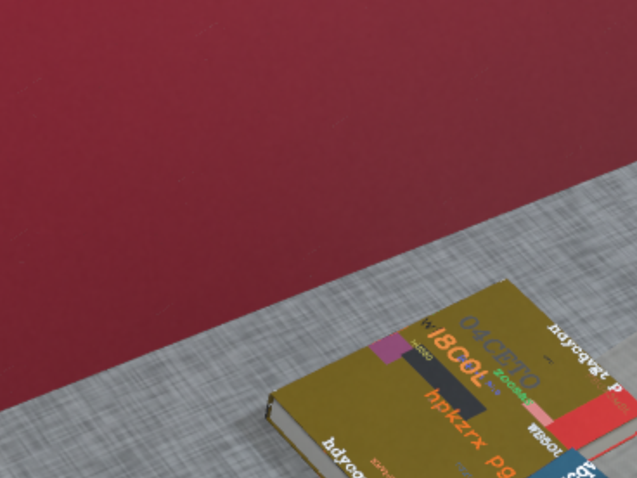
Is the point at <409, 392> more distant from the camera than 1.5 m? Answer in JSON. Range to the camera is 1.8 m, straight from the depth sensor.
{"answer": true}

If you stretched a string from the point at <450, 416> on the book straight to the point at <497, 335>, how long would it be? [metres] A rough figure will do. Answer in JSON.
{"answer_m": 0.1}

